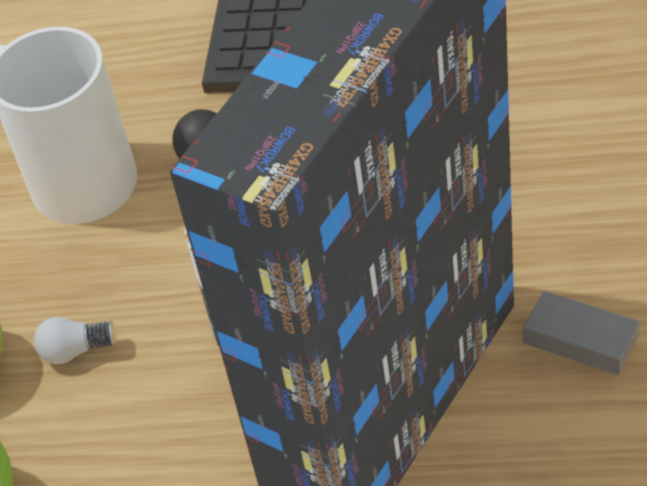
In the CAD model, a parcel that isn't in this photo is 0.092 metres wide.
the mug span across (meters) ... 0.072
